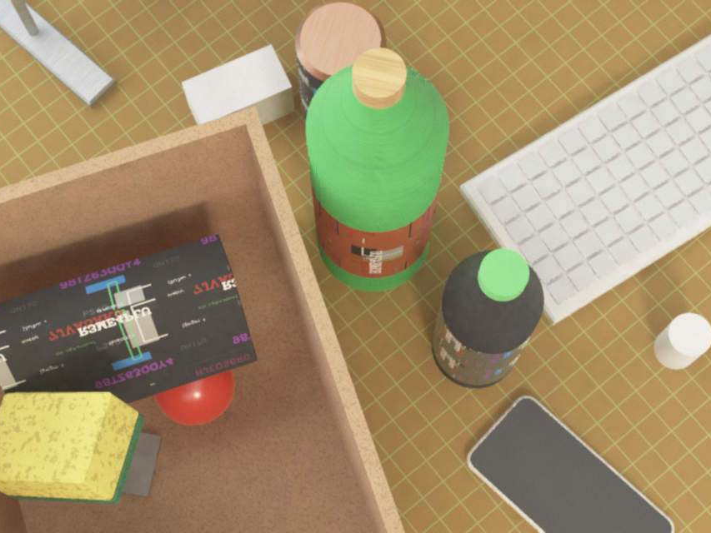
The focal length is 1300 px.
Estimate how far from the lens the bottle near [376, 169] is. 771 millimetres.
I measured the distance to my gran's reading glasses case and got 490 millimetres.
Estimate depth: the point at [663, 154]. 1024 millimetres.
